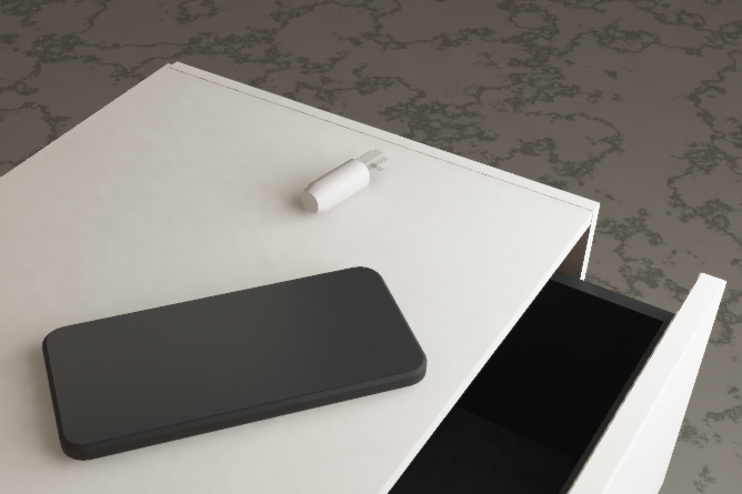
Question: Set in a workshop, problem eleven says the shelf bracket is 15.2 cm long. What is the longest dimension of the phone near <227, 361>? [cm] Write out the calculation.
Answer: Distance ≈ 44.3 cm
Opposite edges: (52, 398), (406, 320)
Size in the image = sqrt((406 - 52)^2 + (398 - 320)^2) = 362 px
Focal length ≈ 1110 px
Actual size = distance * size in the image / focal length = 44.3 * 362 / 1110 = 14.4 cm
